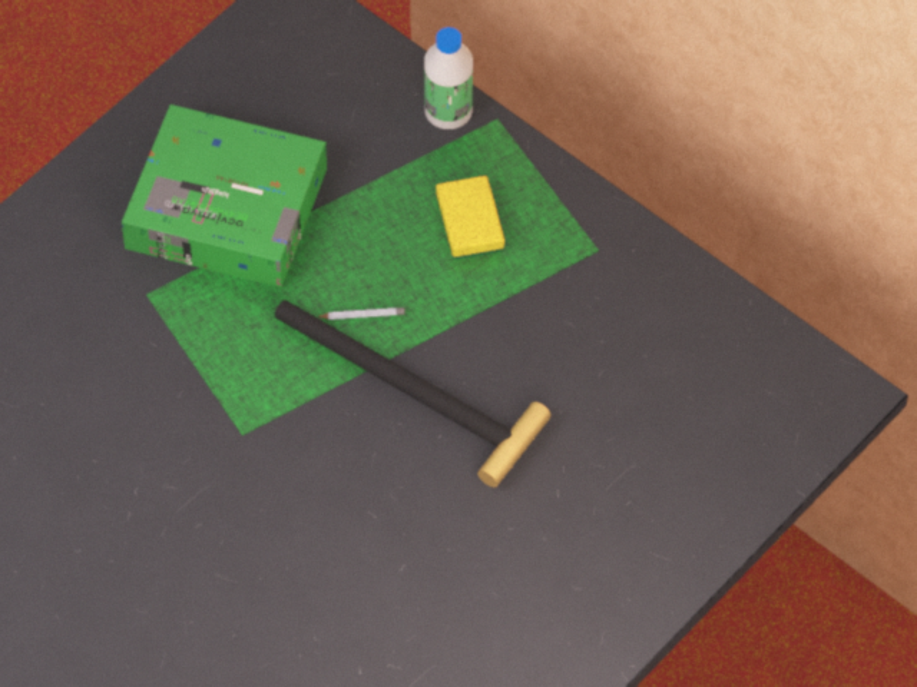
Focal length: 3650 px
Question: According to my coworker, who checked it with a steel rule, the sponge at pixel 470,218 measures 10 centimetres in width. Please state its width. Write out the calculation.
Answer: True size: about 10.0 cm (as stated)
No estimate is needed, so the answer is 10.0 cm.
